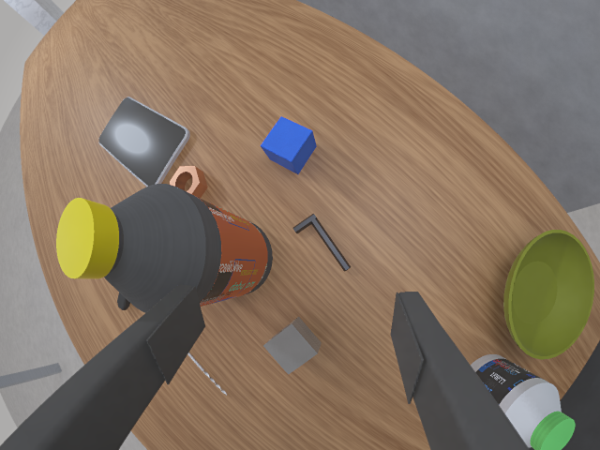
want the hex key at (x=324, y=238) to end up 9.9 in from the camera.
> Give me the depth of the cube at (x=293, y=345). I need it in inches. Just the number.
7.5
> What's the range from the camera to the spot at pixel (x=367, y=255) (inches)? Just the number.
8.6
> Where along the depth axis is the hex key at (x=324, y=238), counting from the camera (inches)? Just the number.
8.7
